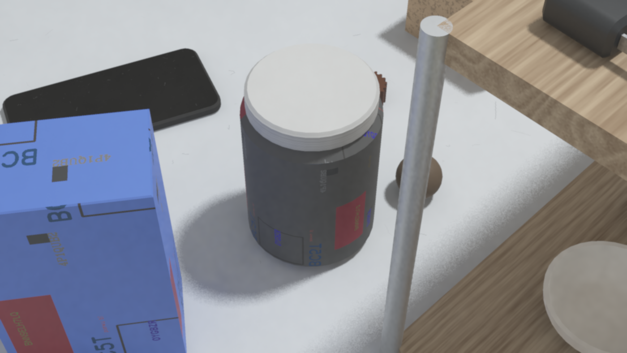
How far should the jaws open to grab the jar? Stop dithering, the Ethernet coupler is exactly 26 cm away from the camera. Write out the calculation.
Distance from the camera ≈ 52.3 cm
Edge pixels: (242, 148), (379, 161)
Apparent size = √((379 − 242)² + (161 − 148)²) = 138 px
Focal length ≈ 870 px
Physical size = distance from the camera × apparent size ÷ focal length = 52.3 × 138 ÷ 870 = 8.3 cm
